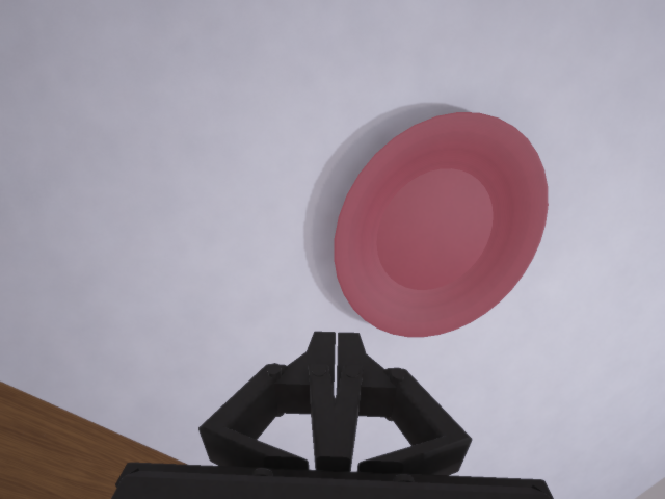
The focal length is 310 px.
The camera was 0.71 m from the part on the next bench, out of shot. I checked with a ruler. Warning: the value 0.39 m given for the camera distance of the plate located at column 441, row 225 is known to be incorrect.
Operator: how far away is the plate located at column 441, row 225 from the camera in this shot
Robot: 0.339 m
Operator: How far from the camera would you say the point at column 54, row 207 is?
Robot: 0.251 m
